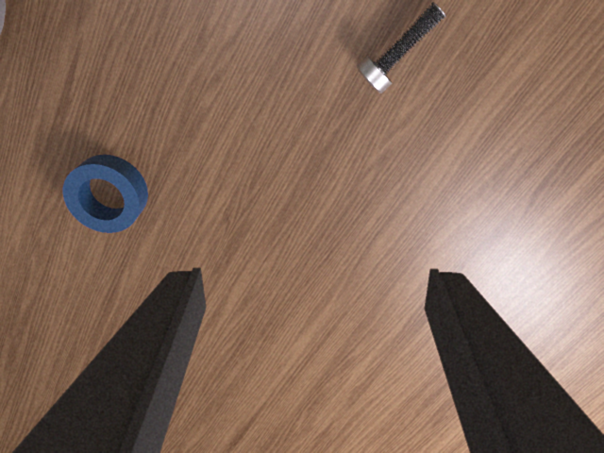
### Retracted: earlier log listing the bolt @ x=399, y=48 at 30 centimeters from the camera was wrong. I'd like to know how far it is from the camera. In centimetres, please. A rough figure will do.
About 27 centimeters.

